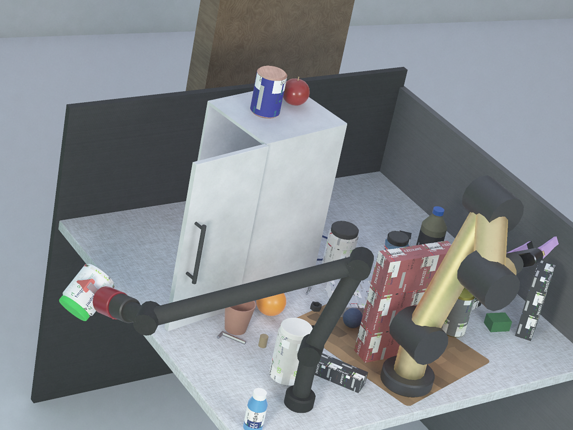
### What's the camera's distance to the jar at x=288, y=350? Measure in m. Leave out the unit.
3.68

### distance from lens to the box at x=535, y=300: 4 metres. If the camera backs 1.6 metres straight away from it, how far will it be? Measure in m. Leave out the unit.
5.6

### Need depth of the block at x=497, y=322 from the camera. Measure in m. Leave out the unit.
4.05

